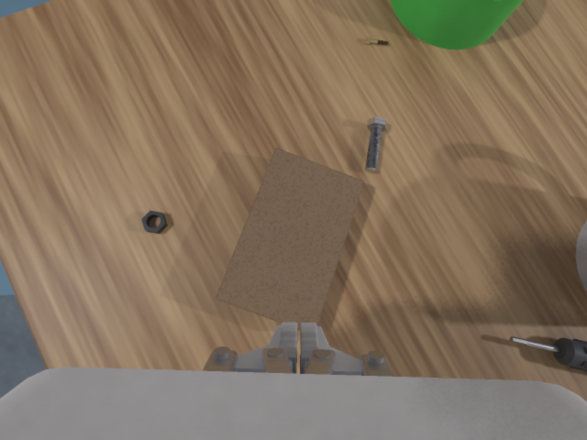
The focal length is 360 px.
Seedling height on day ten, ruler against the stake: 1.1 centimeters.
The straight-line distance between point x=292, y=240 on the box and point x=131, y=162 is 11.9 centimeters.
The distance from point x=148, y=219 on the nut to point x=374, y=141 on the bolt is 15.8 centimeters.
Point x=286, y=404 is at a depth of 5.6 centimeters.
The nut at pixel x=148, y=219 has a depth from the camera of 22.3 centimeters.
